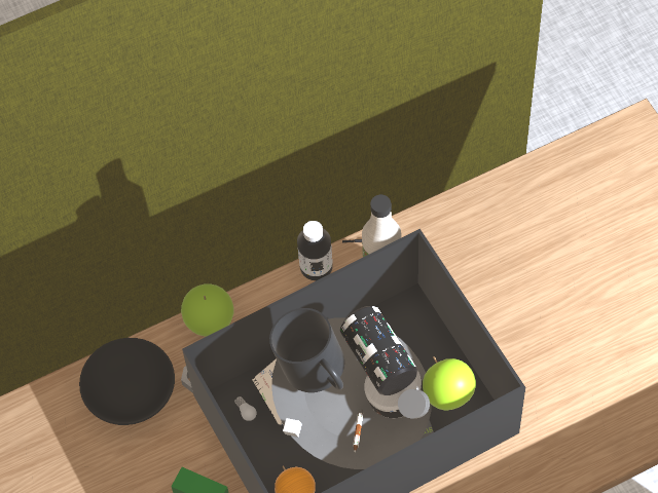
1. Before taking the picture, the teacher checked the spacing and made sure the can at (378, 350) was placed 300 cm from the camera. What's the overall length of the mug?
About 14 cm
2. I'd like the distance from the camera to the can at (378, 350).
300 cm
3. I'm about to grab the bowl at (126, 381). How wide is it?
About 16 cm
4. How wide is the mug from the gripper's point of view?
About 10 cm
